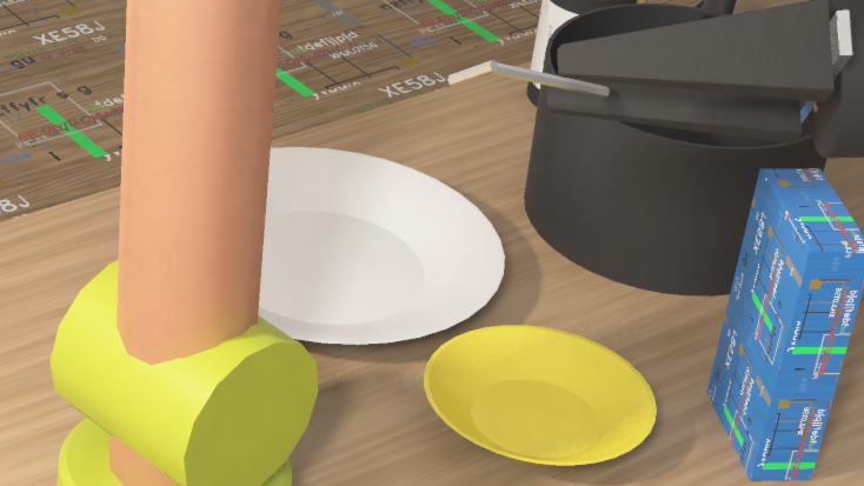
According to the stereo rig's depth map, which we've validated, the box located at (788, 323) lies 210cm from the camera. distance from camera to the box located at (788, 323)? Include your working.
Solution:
Distance from the camera = 210.0 cm (given)
Answer: 210.0 cm
